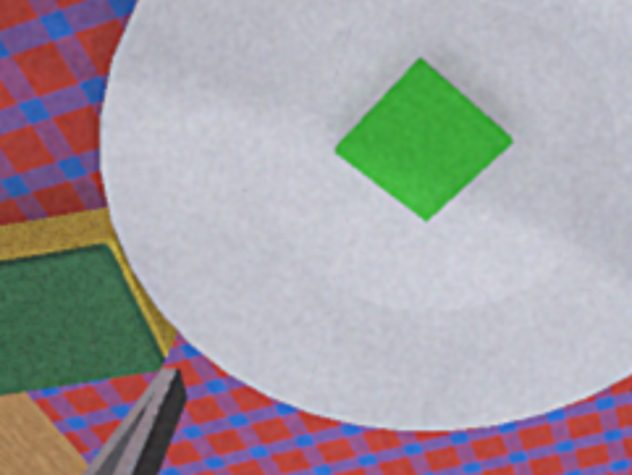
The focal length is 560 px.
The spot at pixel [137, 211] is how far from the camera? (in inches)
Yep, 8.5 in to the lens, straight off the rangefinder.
8.5 in.

